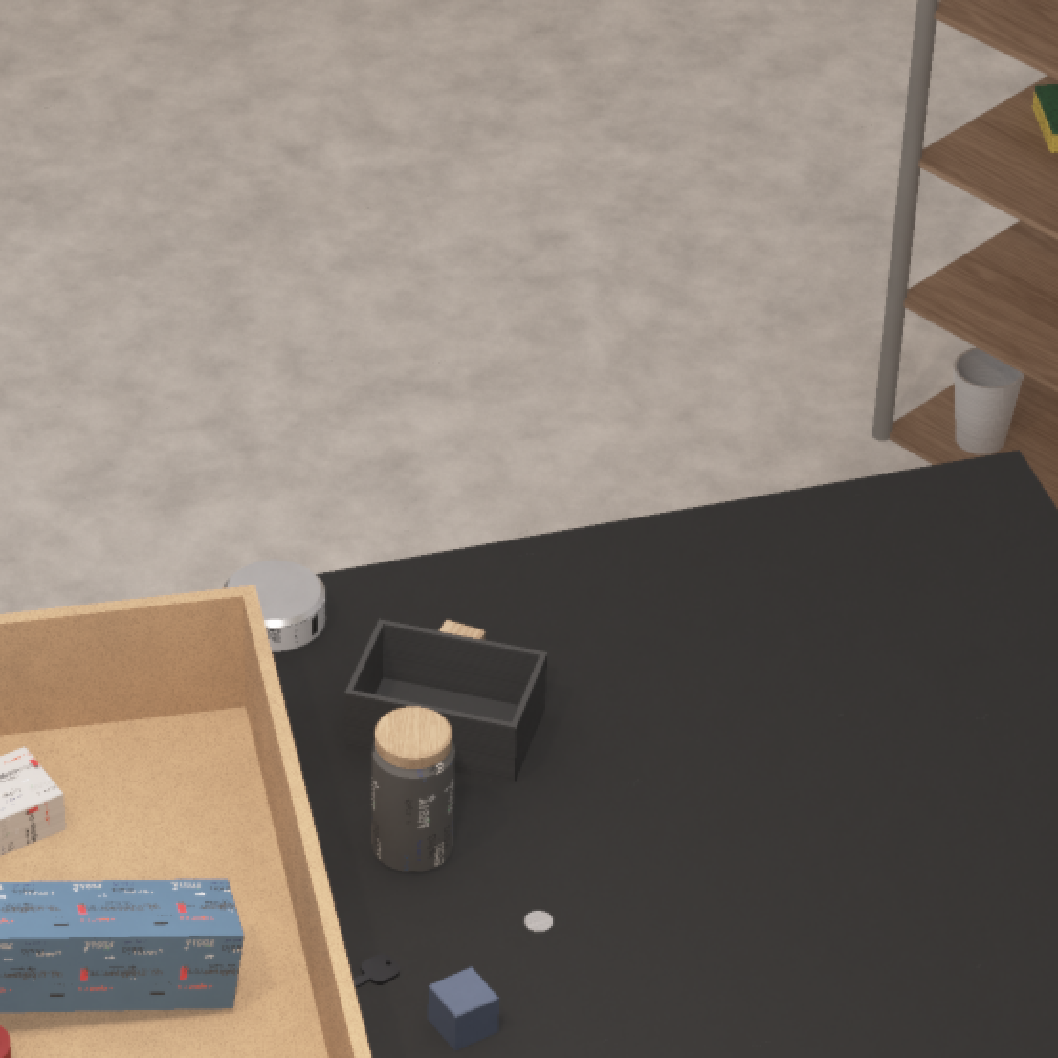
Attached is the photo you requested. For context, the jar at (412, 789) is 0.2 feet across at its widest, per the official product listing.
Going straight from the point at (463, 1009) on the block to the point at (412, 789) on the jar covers 0.6 feet.
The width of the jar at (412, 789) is 0.2 feet.
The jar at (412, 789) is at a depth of 10 feet.
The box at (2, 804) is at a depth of 10.3 feet.
